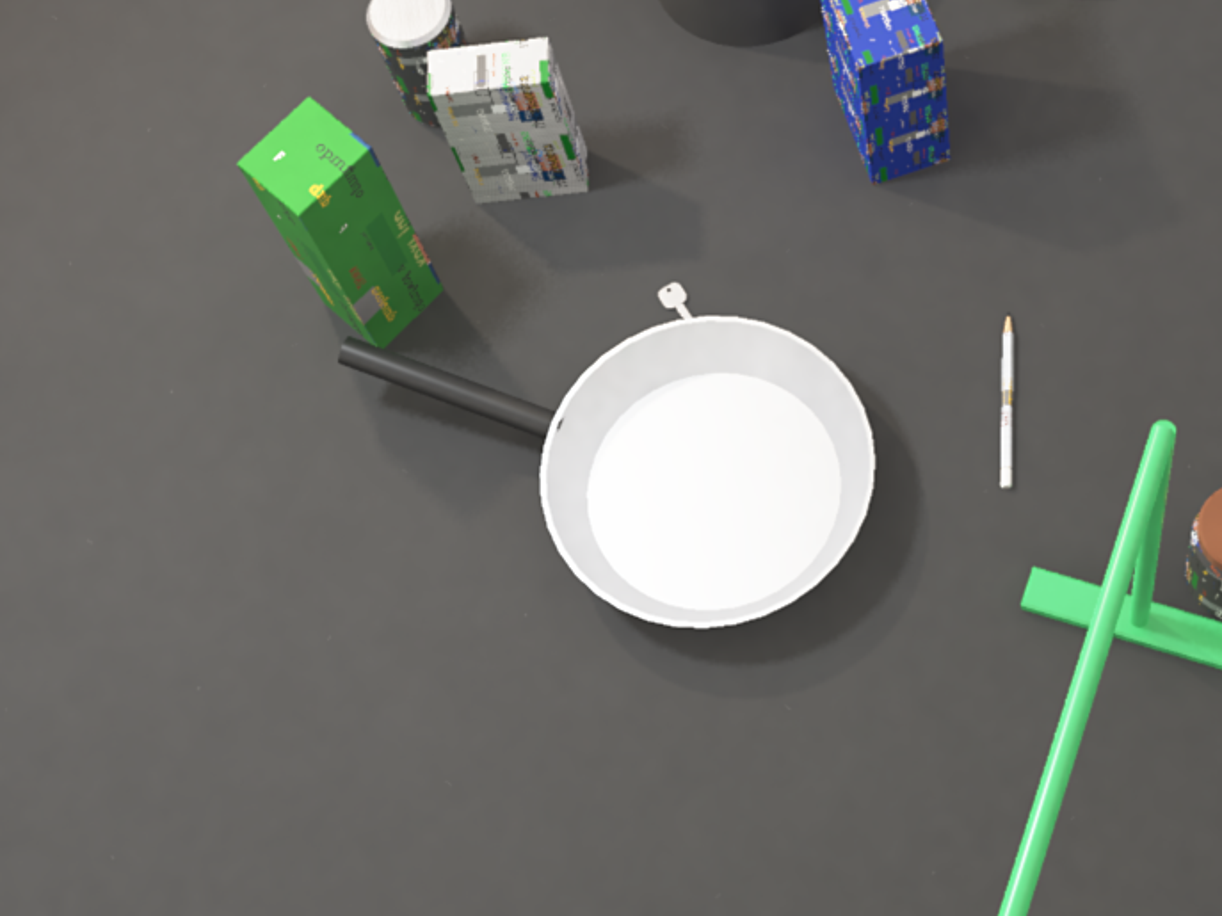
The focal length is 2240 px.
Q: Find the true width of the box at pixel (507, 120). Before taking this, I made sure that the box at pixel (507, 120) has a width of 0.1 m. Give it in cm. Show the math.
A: Actual span: about 10.0 cm (your figure)
Answer: 10.0 cm
